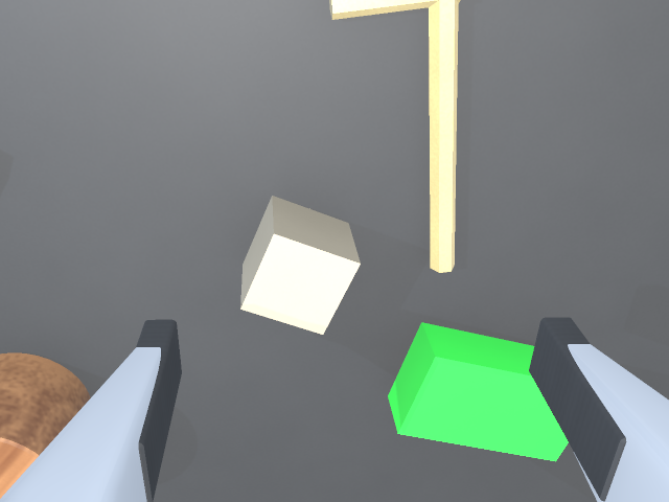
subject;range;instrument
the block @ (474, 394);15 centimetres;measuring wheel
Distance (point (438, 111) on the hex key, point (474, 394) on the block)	6.9 centimetres
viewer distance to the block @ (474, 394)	15 centimetres
